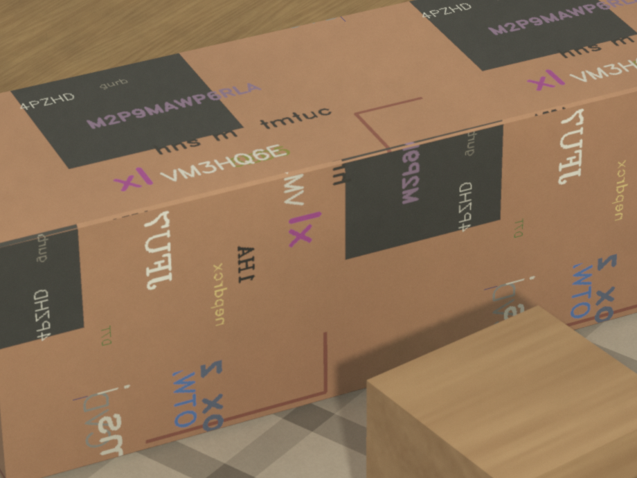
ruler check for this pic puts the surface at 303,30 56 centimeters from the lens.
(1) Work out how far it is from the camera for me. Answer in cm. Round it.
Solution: 56 centimeters
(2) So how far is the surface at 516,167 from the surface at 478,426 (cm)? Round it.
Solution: 8 centimeters
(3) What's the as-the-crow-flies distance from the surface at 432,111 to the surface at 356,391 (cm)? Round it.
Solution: 6 centimeters
